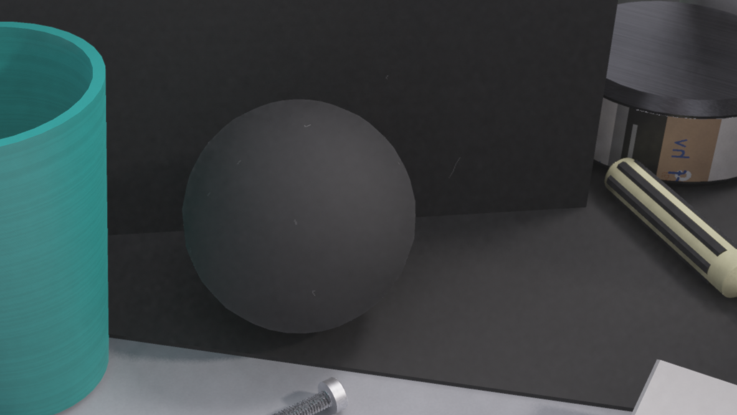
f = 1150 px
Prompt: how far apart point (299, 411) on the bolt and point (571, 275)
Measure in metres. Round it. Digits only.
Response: 0.11

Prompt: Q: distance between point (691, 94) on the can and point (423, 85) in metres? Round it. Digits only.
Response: 0.1

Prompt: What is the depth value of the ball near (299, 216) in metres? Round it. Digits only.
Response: 0.3

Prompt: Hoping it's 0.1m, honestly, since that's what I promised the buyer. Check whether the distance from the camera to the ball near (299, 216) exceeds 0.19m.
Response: Yes

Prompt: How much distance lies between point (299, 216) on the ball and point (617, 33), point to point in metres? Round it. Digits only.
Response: 0.18

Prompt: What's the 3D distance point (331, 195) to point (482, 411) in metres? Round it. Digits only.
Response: 0.07

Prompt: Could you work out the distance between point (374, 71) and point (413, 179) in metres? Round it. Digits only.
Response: 0.04

